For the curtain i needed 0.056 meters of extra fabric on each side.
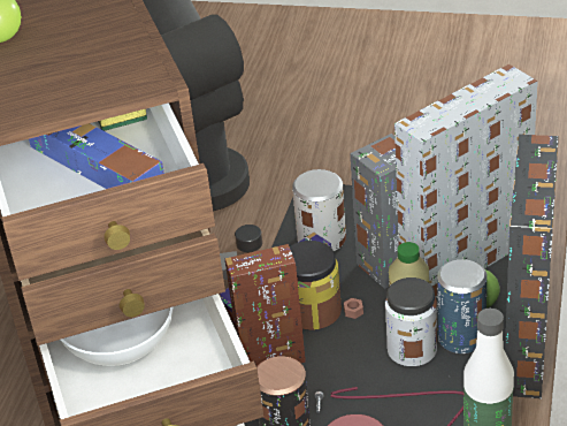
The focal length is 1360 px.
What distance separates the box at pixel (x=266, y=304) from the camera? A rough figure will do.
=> I'd say 1.8 meters.
